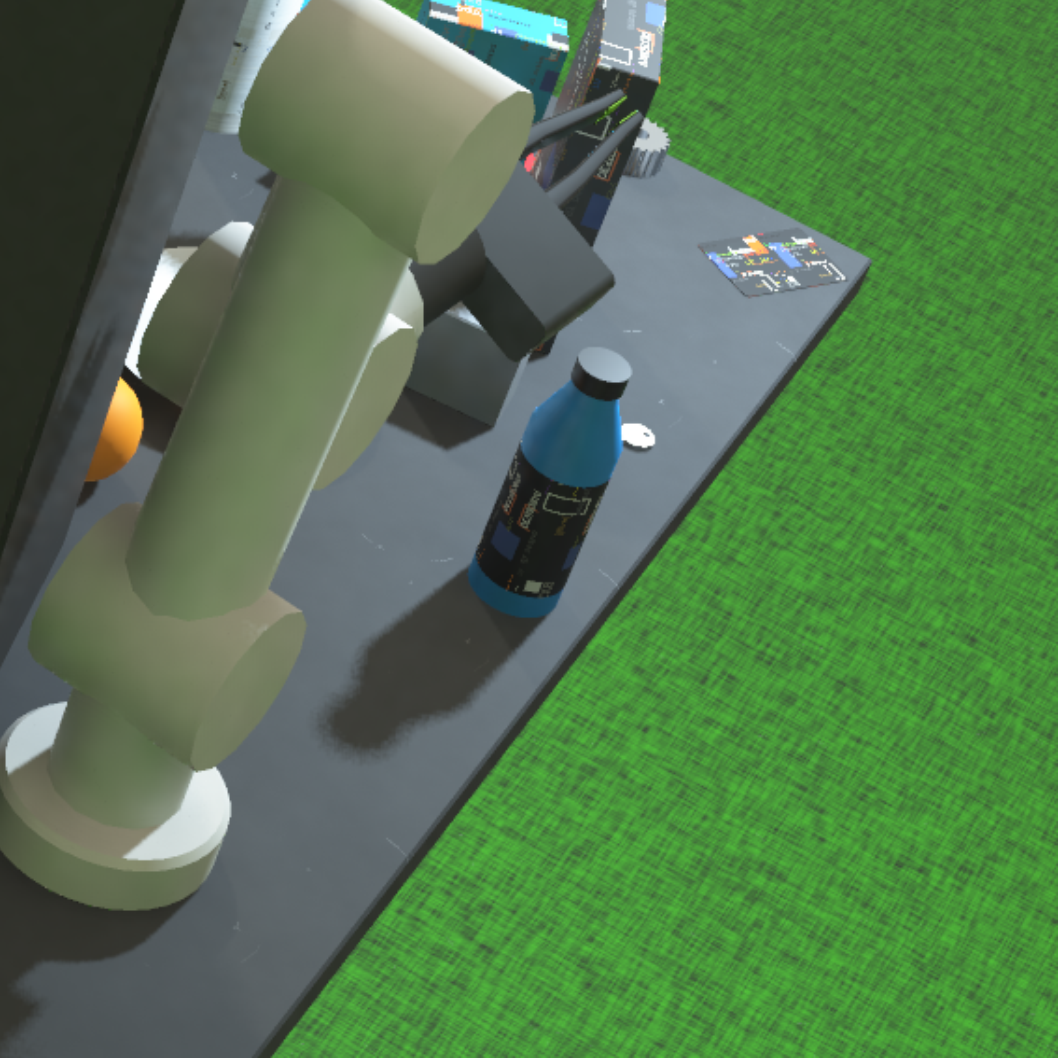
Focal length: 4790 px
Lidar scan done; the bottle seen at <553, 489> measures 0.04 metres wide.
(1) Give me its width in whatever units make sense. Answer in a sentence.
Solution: The bottle seen at <553, 489> measures 0.04 metres across.
